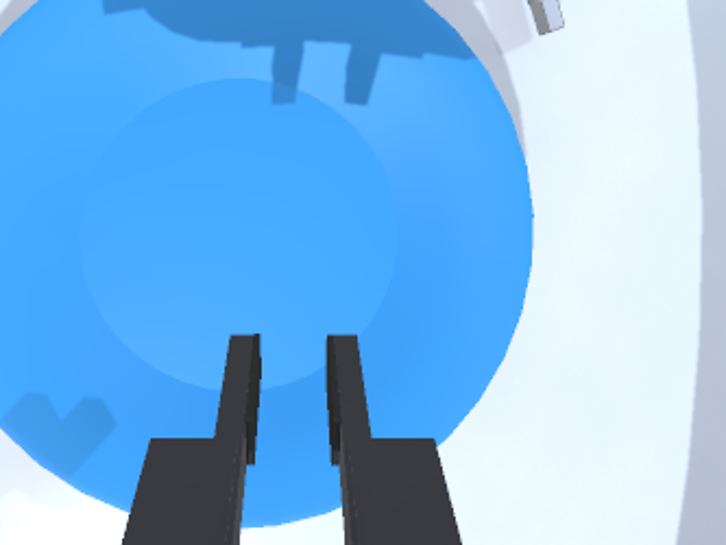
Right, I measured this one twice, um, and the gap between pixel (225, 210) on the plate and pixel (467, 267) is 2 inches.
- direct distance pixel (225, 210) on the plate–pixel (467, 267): 2 inches
